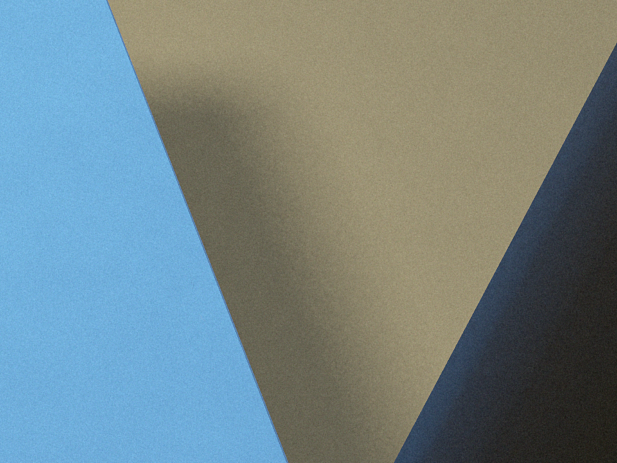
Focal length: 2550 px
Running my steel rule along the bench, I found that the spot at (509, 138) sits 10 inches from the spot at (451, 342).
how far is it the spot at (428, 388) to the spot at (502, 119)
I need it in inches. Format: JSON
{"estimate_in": 13}

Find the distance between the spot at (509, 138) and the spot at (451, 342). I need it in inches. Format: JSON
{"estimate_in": 10}

